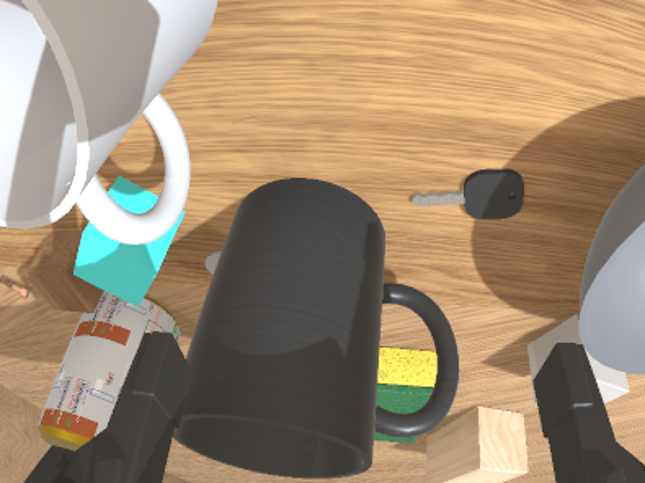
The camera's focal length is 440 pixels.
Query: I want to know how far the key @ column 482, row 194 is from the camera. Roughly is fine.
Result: 0.18 metres
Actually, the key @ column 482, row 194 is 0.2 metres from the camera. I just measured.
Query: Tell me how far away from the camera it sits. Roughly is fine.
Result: 0.2 metres
